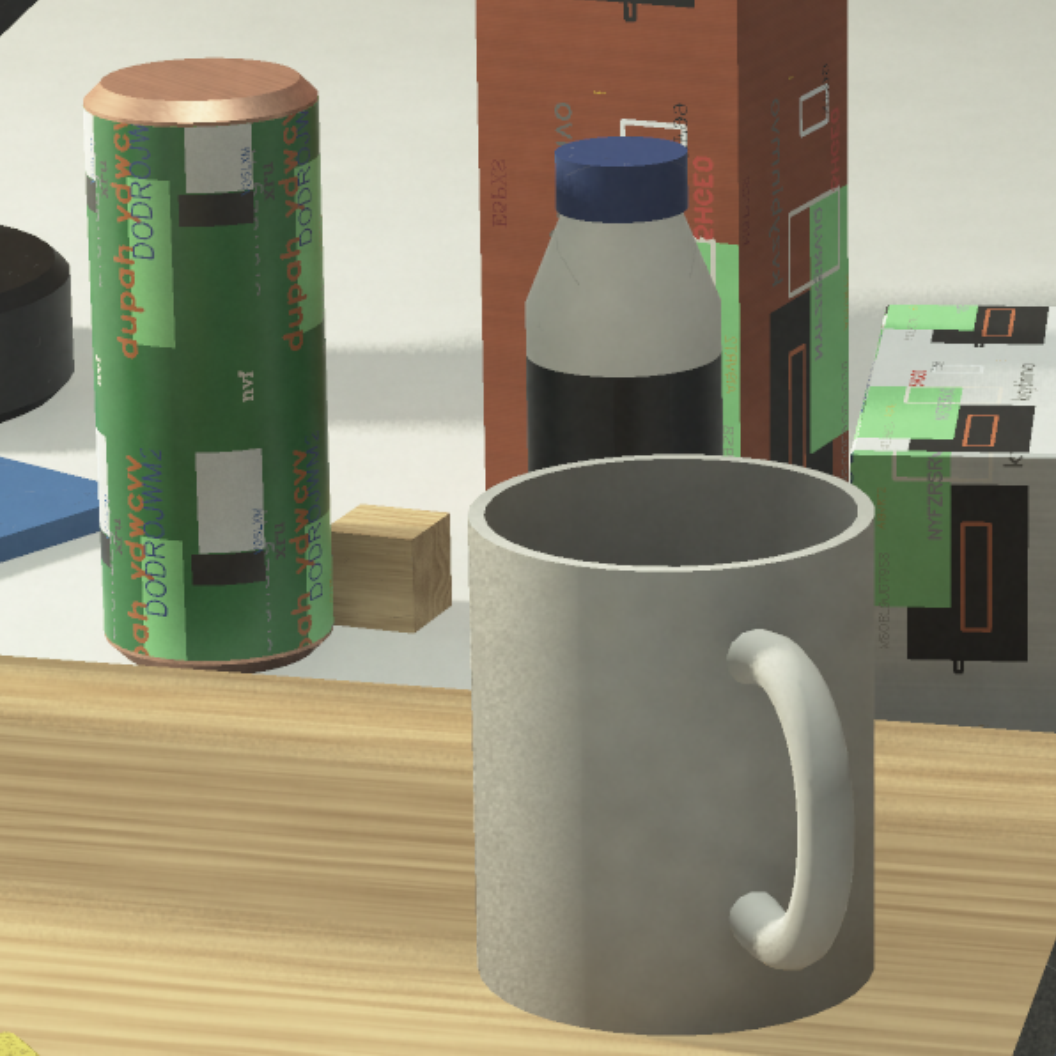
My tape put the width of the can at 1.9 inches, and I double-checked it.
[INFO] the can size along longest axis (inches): 5.1
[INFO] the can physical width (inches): 1.9
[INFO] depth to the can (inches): 46.6
